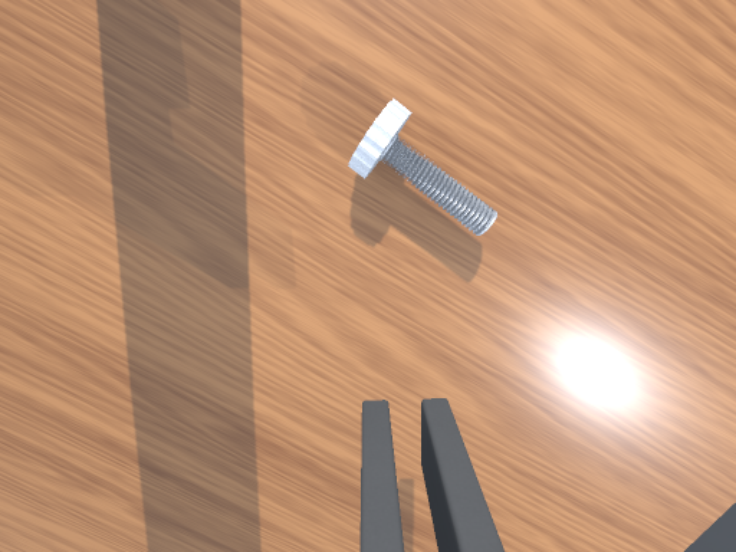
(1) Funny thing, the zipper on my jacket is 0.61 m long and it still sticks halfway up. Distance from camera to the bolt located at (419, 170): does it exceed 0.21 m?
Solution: no
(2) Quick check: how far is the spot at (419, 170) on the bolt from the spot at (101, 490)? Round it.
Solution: 0.23 m
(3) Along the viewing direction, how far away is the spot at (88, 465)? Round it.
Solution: 0.2 m
